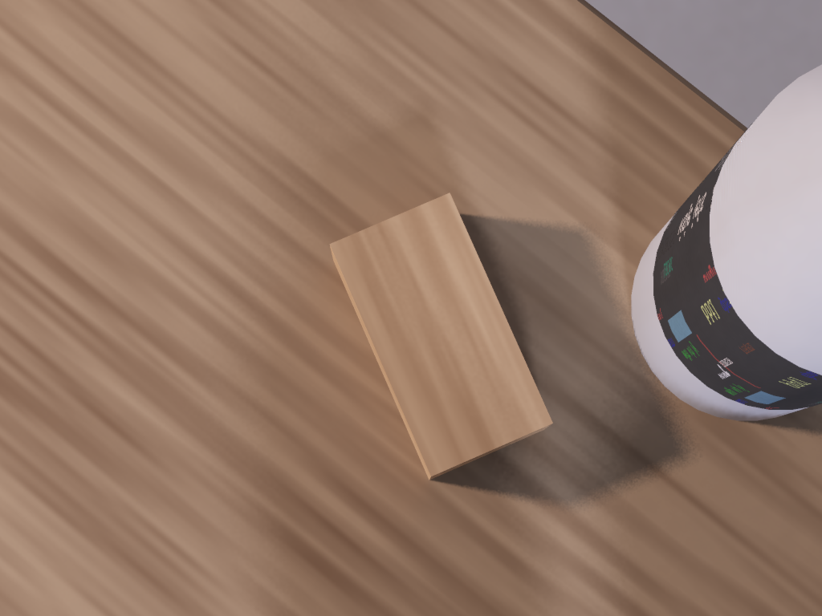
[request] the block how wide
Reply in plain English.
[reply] Width-wise, the block comes in at 3.3 cm.
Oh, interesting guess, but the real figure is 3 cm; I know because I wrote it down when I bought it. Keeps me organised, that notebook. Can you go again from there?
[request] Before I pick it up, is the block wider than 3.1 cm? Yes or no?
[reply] No
